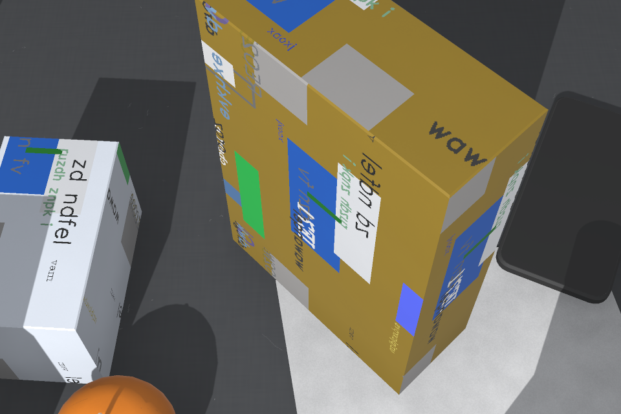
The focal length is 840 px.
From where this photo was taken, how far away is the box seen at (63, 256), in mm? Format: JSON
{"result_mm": 449}

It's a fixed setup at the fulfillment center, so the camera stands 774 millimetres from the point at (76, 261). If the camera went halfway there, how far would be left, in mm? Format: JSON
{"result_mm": 387}

